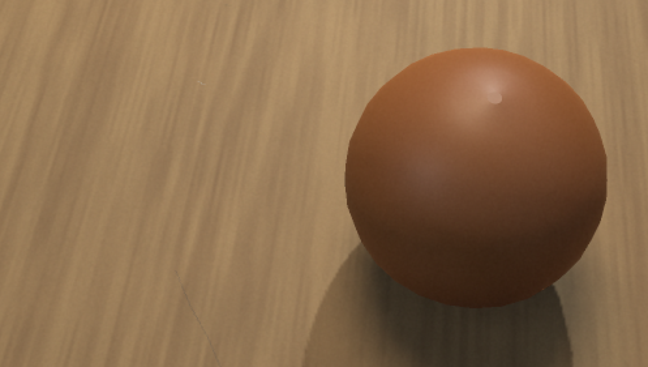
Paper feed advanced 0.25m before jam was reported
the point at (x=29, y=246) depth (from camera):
0.229m.
